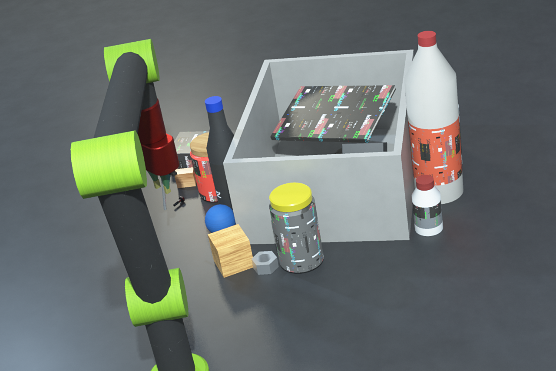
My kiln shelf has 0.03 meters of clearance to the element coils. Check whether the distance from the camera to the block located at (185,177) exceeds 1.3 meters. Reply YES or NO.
YES.

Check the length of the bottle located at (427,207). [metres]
0.1 meters end to end.

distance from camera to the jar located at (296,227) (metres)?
The depth is 1.6 meters.

